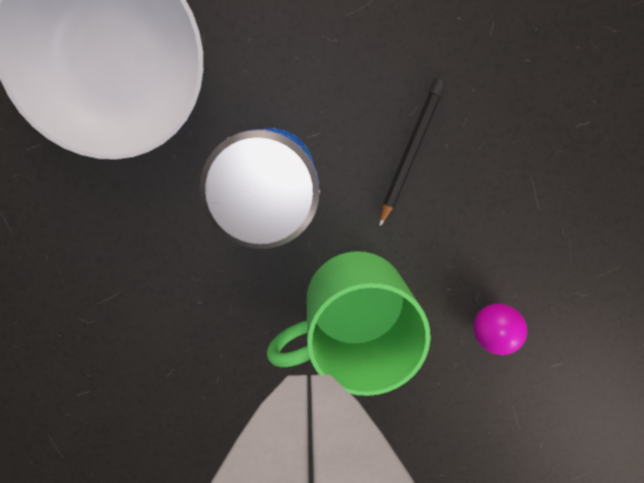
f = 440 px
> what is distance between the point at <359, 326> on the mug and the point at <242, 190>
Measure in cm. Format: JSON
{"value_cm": 20}
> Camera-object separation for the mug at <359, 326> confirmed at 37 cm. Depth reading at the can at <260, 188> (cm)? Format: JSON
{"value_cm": 22.7}
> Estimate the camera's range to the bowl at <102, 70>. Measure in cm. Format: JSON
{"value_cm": 31.1}
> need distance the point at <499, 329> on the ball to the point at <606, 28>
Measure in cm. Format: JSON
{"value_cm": 23.4}
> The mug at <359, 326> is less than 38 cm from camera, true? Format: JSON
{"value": true}
